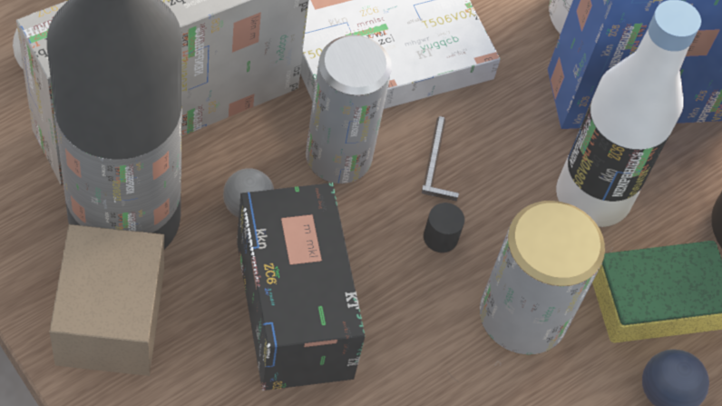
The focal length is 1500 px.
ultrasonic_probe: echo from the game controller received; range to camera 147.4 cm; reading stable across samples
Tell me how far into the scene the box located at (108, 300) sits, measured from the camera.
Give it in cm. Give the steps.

Real span ≈ 7.4 cm
Opposite edges: (56, 292), (159, 306)
Span in pixels = √((159 - 56)² + (306 - 292)²) = 104 px
Depth = focal length × real span / span in pixels = 1500 × 7.4 / 104 = 106.7 cm
